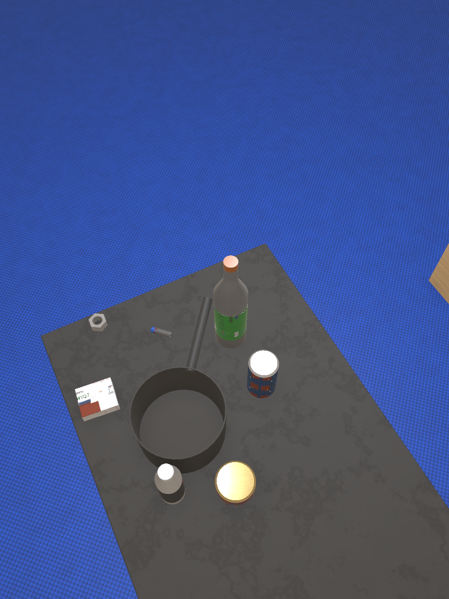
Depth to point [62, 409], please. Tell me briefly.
The distance from the camera to point [62, 409] is 2.006m.
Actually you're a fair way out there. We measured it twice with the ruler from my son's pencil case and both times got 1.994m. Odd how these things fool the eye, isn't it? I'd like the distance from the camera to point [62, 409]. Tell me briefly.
Along the camera's viewing axis, point [62, 409] is 1.994m out.
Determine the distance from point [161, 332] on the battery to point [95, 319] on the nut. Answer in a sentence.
A string stretched from point [161, 332] on the battery to point [95, 319] on the nut would measure 0.171m.
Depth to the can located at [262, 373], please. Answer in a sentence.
In camera coordinates, the can located at [262, 373] has a depth of 1.147m.
